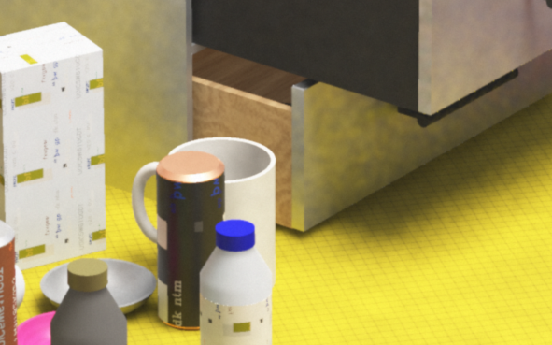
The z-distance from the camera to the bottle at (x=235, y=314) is 3.88 m.
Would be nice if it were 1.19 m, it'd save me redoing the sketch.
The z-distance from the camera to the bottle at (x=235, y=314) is 3.88 m.
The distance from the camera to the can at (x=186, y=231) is 3.97 m.
